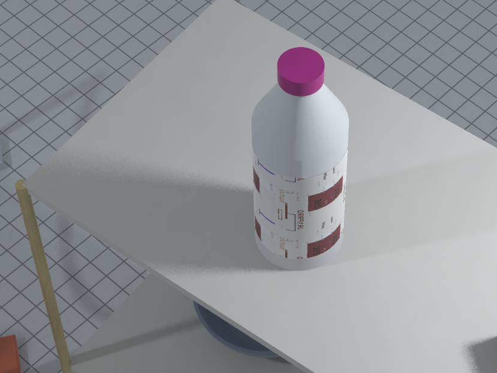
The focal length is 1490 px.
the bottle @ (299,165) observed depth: 97.6 cm
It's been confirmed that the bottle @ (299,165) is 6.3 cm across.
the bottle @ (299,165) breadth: 6.3 cm
